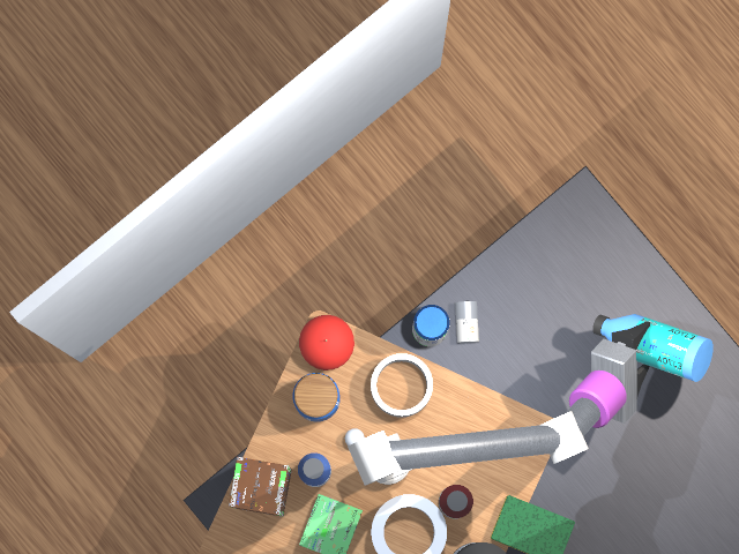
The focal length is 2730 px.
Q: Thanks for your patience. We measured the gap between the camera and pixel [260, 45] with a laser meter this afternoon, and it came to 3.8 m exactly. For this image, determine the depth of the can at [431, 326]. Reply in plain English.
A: It's 3.17 m away.
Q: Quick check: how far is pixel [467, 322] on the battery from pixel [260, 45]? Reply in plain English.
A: It comes to 0.72 m.
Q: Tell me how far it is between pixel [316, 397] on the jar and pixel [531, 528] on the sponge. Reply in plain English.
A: It comes to 0.3 m.
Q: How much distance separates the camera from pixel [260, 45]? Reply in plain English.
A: 3.8 m.
